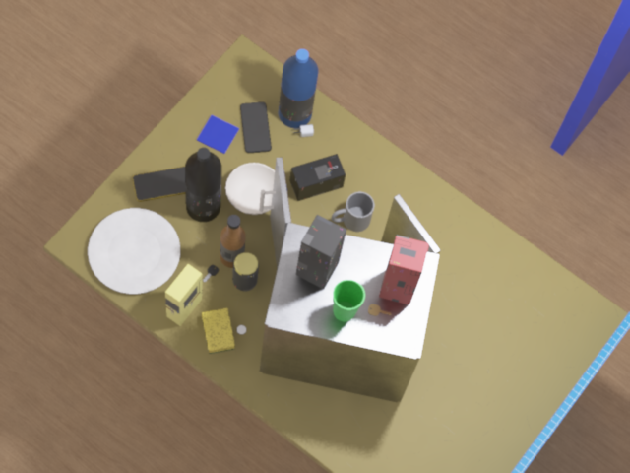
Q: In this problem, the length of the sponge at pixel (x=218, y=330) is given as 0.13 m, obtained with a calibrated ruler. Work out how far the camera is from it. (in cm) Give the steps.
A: Physical size ≈ 13.0 cm (your figure)
Edge pixels: (214, 311), (222, 350)
Size in pixels = sqrt((222 - 214)^2 + (350 - 311)^2) = 40 px
Focal length ≈ 1510 px
Depth = focal length * physical size / size in pixels = 1510 * 13.0 / 40 = 490.8 cm
